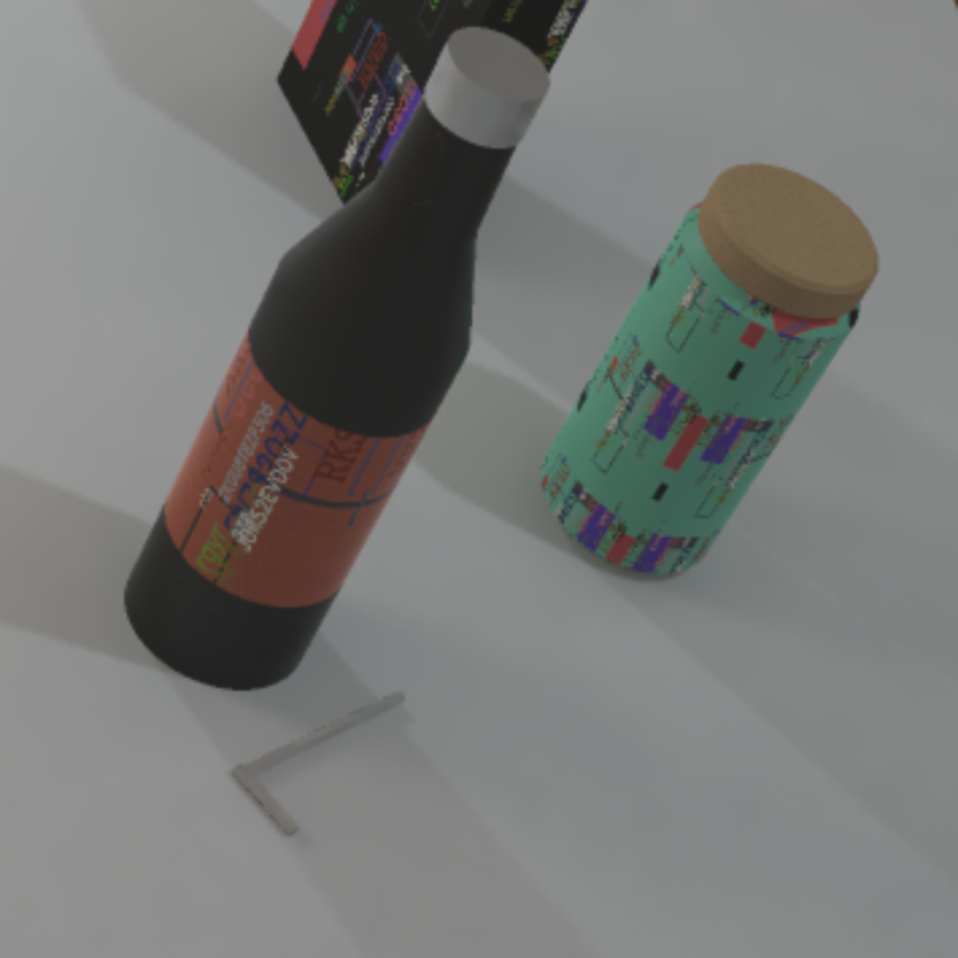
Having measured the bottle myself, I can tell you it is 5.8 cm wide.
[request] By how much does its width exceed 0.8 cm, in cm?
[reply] 5 cm.
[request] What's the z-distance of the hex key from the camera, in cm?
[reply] 94.9 cm.
